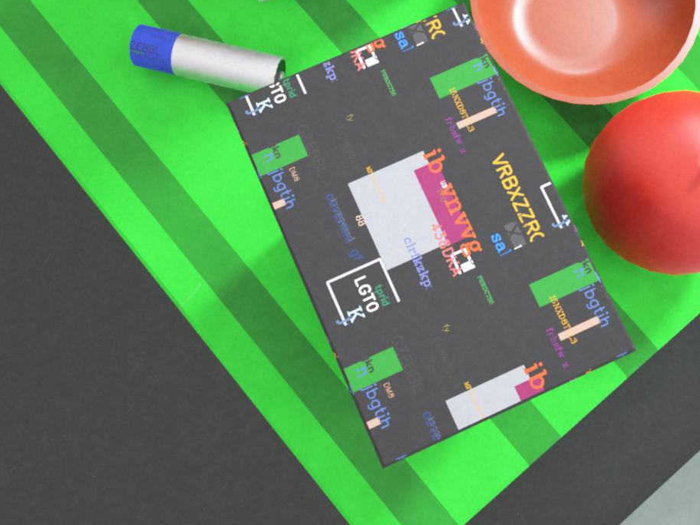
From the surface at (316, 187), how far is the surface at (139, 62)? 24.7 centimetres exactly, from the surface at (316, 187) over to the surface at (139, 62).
24.7 centimetres
